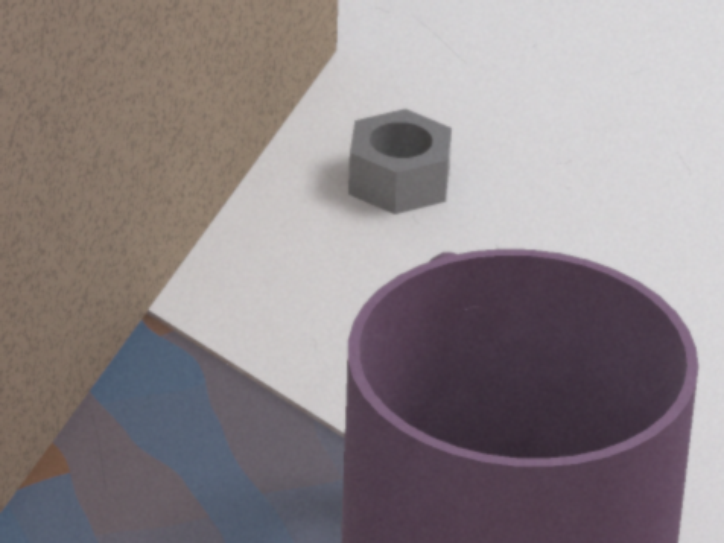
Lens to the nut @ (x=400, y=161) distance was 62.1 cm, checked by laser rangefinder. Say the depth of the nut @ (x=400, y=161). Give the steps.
Distance = 62.1 cm (from the question)
No estimate is needed, so the answer is 62.1 cm.
